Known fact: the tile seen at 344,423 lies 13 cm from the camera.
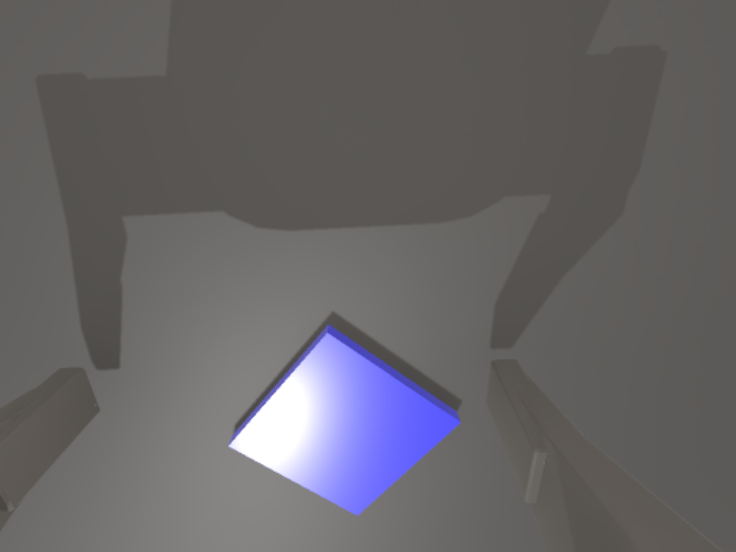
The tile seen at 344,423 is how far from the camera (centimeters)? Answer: 13
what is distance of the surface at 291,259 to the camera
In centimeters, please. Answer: 11.4
